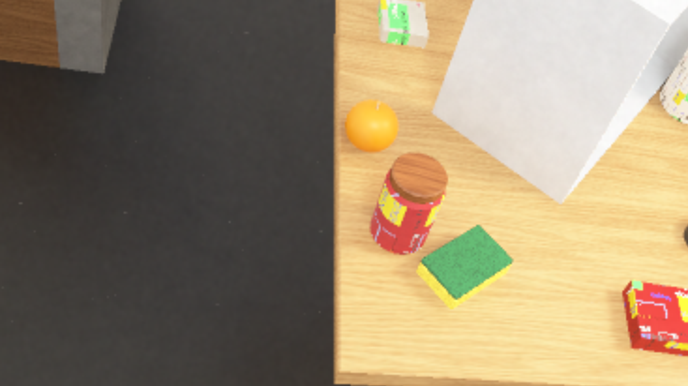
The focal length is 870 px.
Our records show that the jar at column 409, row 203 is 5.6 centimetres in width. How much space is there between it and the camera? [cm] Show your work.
Real size ~ 5.6 cm, as given
Edge pixels: (381, 194), (437, 213)
Size in pixels = sqrt((437 - 381)**2 + (213 - 194)**2) = 59 px
Depth = focal length * real size / size in pixels = 870 * 5.6 / 59 = 82.6 cm
